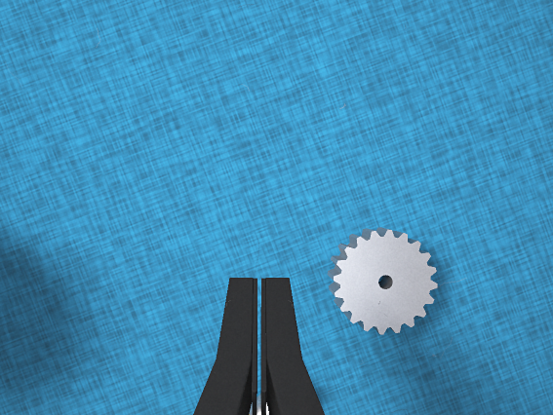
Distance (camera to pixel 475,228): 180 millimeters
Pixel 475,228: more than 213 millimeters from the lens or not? no
